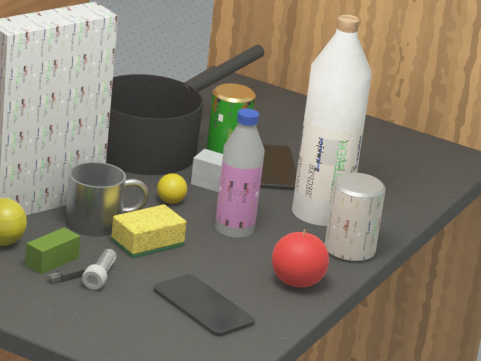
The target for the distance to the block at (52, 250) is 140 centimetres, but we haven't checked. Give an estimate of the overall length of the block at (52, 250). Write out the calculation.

Depth ≈ 252.8 cm
Endpoints: (25, 262), (79, 239)
Size in pixels = √((79 - 25)² + (262 - 239)²) = 59 px
Focal length ≈ 1840 px
True size = depth · size in pixels / focal length = 252.8 · 59 / 1840 = 8.1 cm
